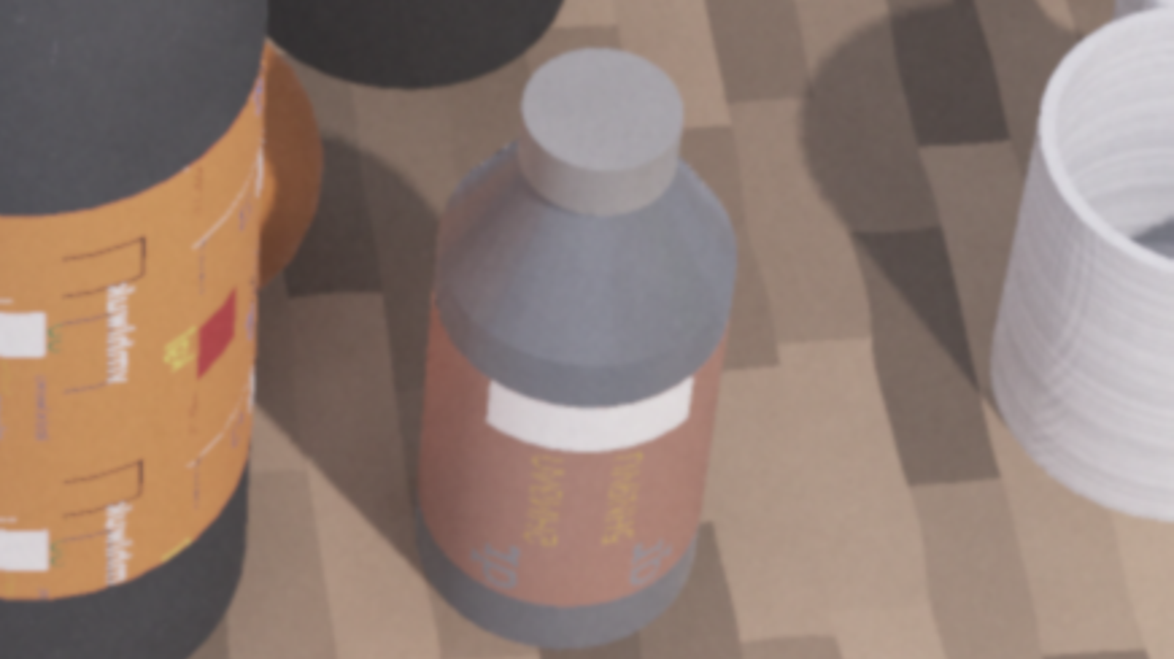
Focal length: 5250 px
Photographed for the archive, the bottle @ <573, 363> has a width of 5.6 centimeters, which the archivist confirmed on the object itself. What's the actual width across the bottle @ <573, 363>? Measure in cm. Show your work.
True size ≈ 5.6 cm (from the question)
There's nothing to calculate: the width is 5.6 cm.
